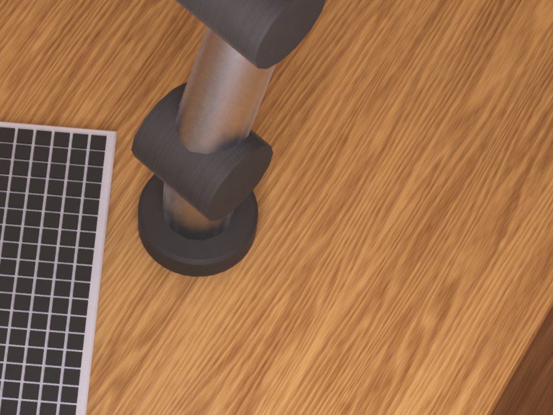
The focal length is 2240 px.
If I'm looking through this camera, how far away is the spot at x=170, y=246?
7.4 feet.

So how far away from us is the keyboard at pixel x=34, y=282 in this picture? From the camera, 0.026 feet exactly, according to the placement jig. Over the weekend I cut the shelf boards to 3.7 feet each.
I think there's been a mix-up: it looks like 7.4 feet, not 0.026 feet.

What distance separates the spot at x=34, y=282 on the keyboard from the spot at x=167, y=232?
0.5 feet.

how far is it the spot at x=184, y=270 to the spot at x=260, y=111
0.7 feet.

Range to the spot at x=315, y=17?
6.6 feet.

